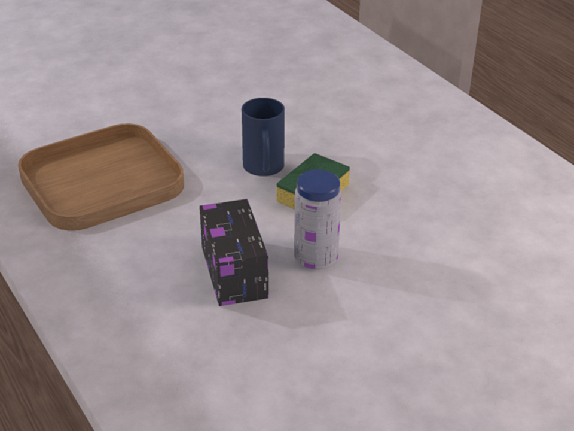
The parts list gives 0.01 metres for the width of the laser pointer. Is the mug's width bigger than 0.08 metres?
No.

